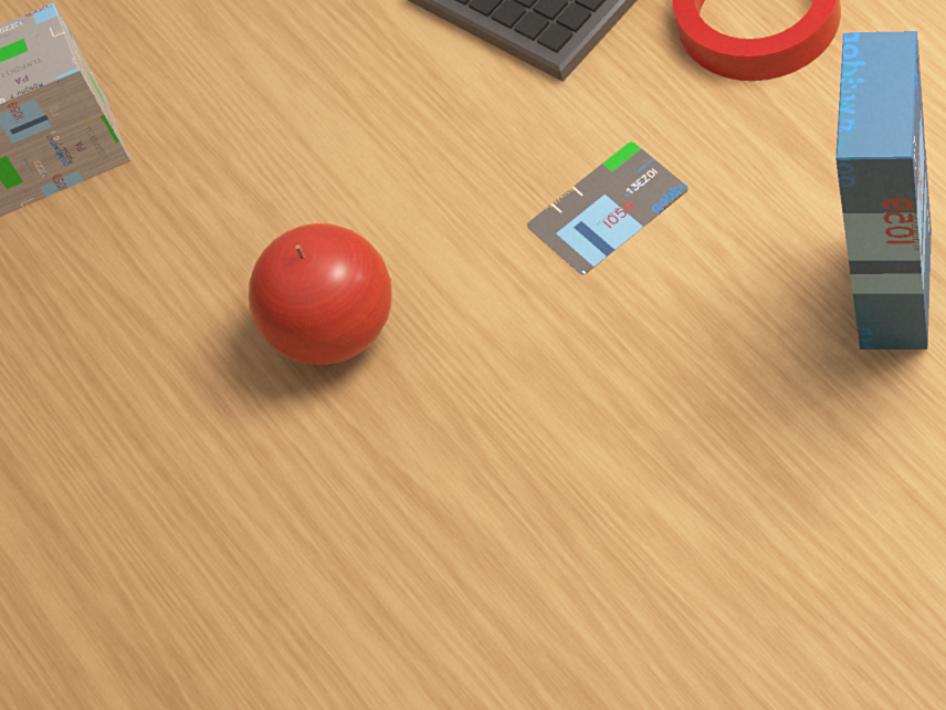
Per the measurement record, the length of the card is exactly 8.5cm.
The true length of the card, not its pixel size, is 8.5cm.
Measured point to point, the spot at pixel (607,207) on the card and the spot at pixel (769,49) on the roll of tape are 14cm apart.
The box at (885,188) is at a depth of 114.4cm.
